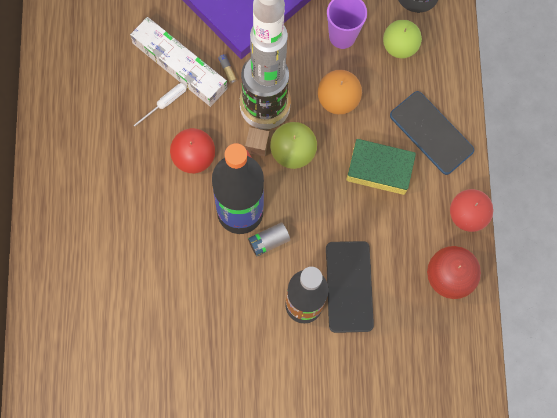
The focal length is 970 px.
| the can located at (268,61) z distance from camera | 1.4 m |
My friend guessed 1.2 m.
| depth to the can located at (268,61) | 1.4 m |
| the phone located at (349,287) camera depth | 1.55 m |
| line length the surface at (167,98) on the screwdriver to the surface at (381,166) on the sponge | 0.37 m |
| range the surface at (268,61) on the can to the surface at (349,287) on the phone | 0.39 m |
